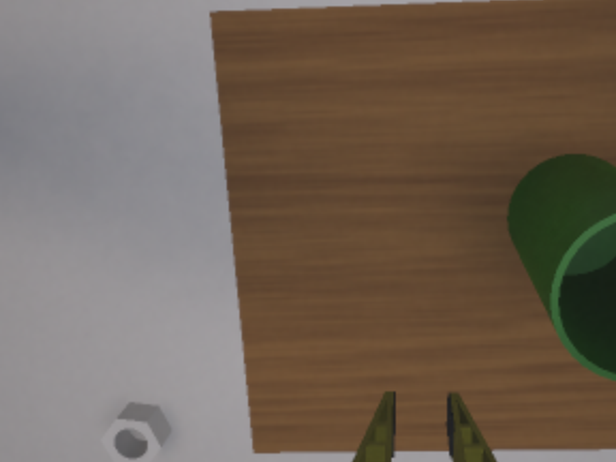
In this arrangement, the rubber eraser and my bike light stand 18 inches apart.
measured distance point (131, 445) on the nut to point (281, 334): 4.8 inches
